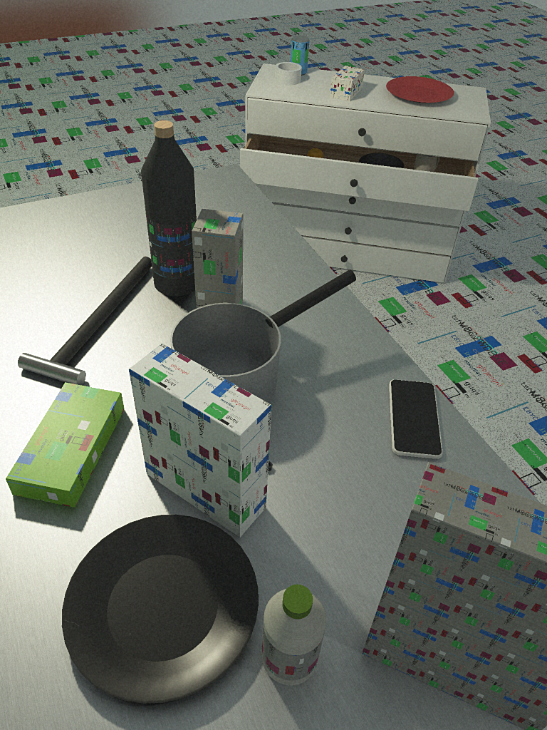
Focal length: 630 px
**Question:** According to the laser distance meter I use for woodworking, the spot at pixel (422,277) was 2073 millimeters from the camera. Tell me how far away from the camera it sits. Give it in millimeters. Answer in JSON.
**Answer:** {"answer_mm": 2073}

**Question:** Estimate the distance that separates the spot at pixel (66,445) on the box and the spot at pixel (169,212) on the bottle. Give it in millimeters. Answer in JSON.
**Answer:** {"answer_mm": 343}

